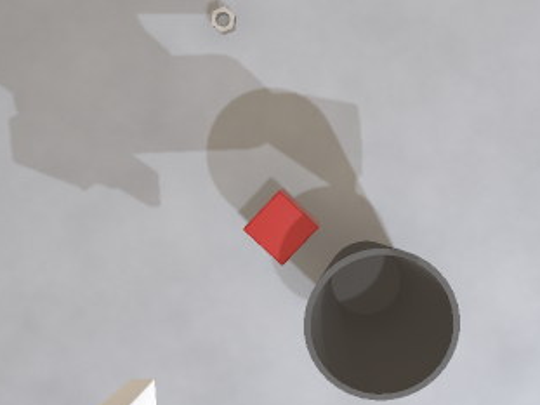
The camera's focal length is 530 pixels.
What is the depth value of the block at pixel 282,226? 302 millimeters
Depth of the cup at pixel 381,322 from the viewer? 310 millimeters
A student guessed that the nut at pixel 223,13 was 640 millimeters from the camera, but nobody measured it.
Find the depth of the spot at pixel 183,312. 344 millimeters
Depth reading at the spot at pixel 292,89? 328 millimeters
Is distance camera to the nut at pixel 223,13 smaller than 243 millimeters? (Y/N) N
